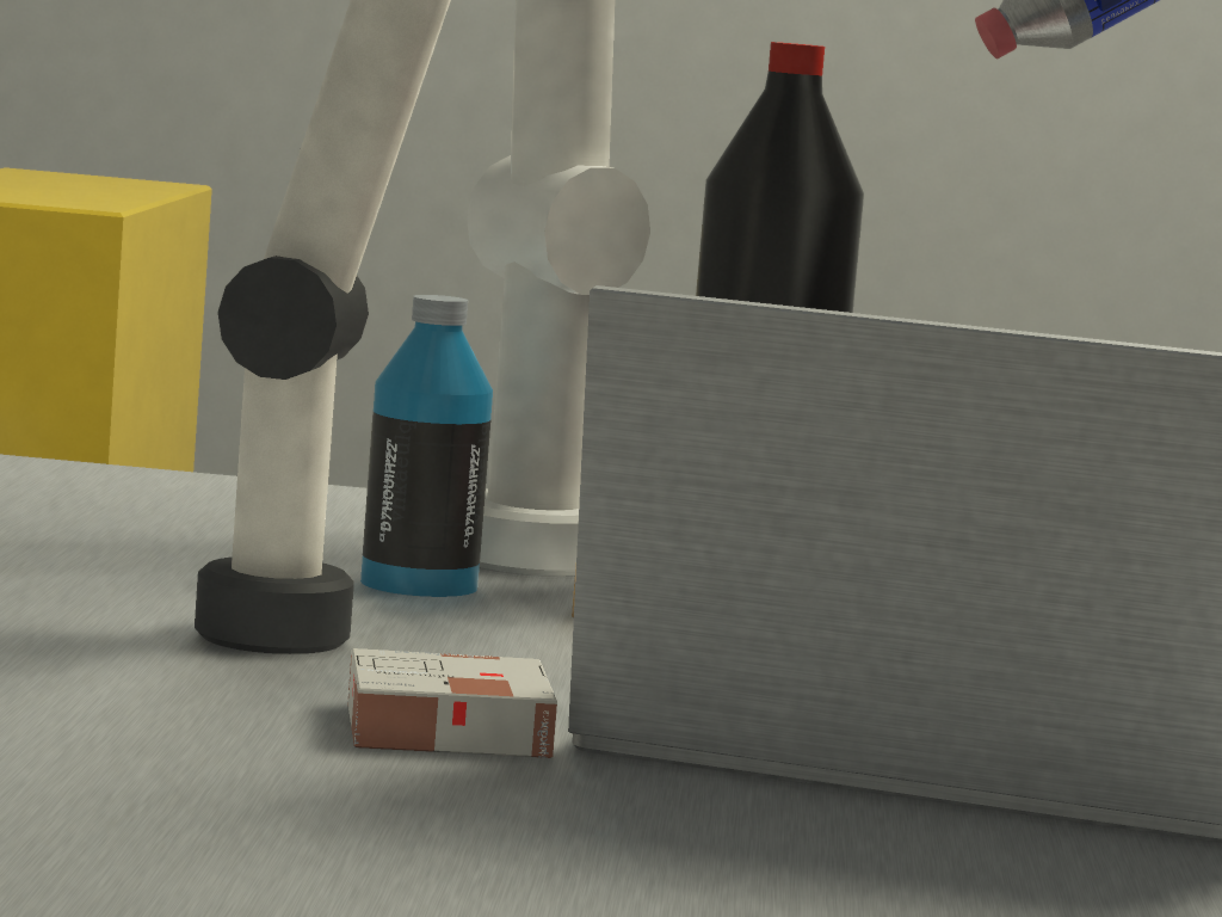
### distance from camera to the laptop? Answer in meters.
1.36

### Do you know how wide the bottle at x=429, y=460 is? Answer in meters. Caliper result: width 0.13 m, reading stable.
0.13

